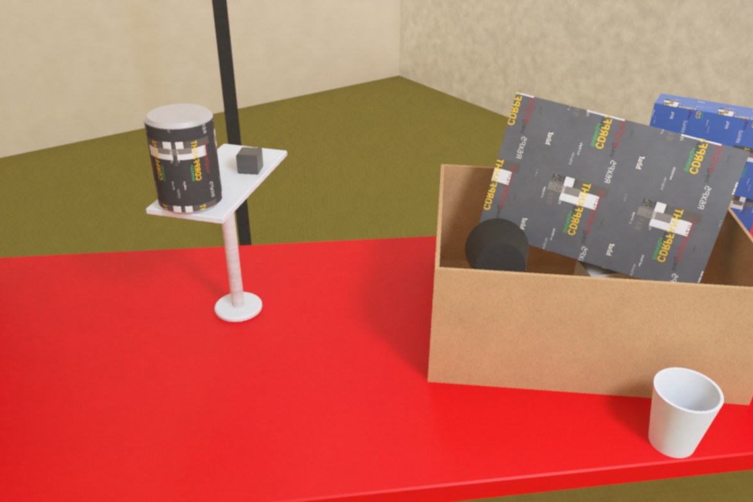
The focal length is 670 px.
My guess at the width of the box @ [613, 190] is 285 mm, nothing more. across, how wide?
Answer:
196 mm
